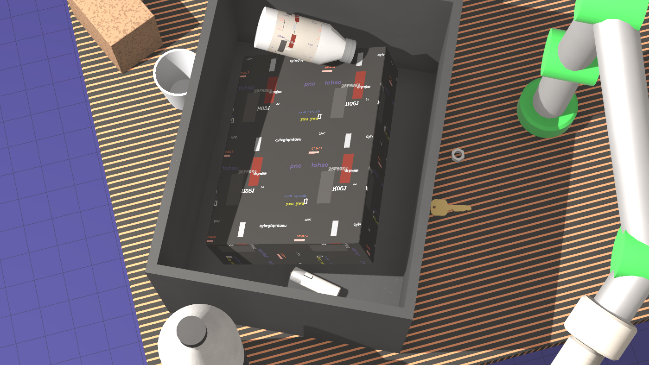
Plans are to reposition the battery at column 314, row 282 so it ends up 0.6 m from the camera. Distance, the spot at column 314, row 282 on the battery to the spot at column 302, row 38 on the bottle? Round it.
0.3 m
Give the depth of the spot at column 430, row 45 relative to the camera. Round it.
1.5 m
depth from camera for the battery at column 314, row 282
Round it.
1.5 m
